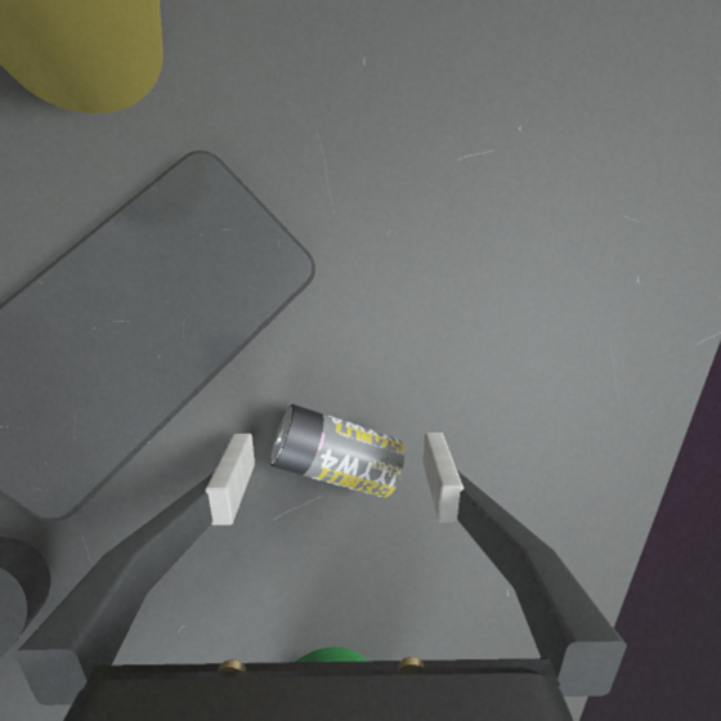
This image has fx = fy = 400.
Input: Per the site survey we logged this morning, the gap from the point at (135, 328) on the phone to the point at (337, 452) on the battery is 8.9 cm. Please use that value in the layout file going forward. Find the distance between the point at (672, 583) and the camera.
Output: 39.9 cm
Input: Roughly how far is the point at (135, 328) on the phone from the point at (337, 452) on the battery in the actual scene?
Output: 8.9 cm
